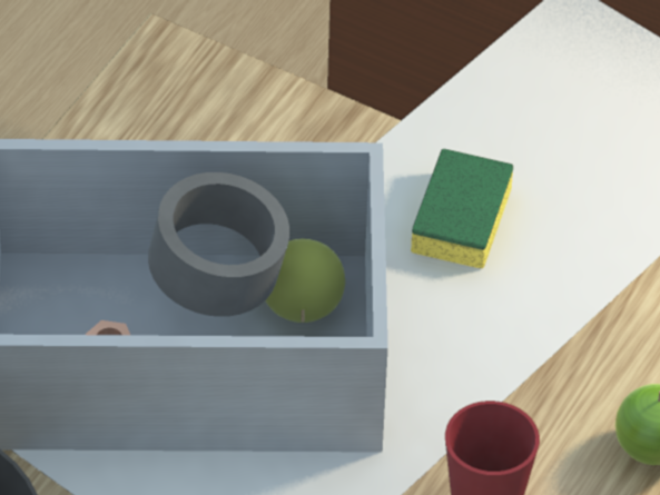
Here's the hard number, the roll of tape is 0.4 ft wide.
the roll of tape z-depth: 11.1 ft
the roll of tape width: 0.4 ft
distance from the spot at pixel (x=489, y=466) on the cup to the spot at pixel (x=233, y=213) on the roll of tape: 1.1 ft
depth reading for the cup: 10.8 ft
